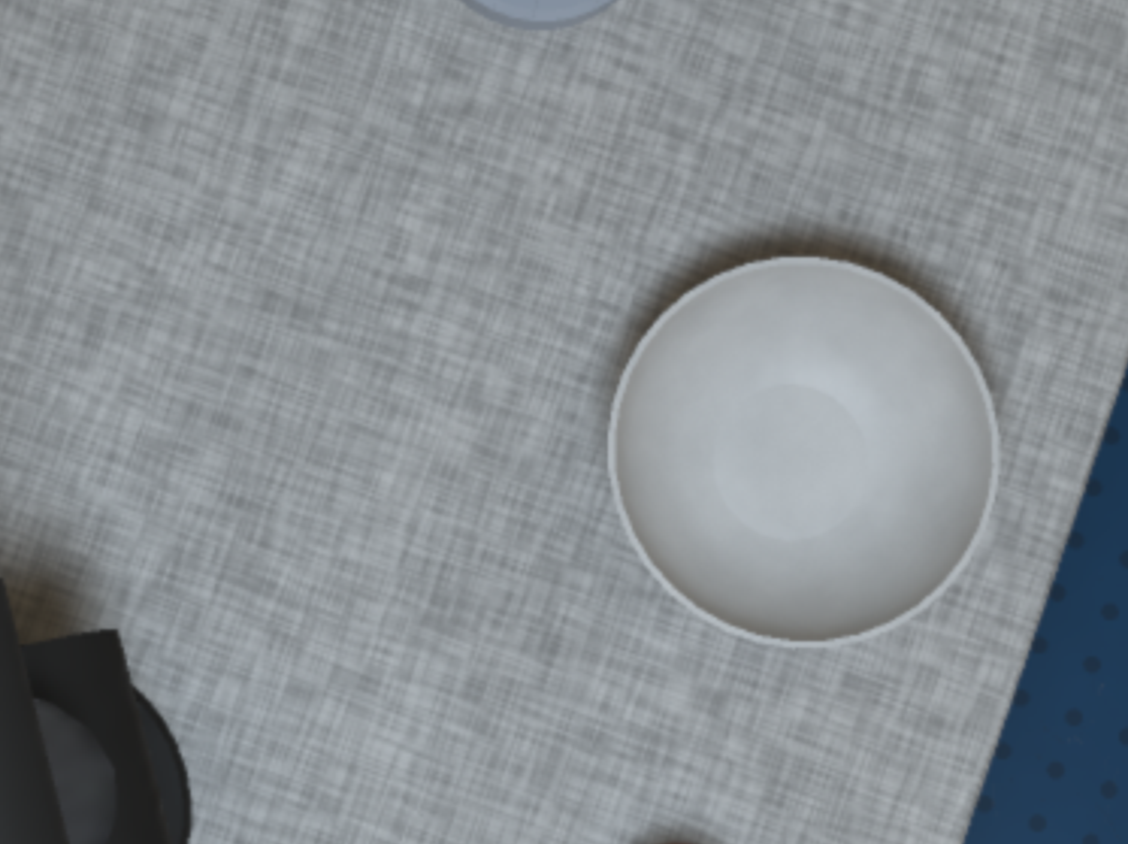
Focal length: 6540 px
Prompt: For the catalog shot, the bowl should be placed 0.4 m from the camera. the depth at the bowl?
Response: around 2.8 m

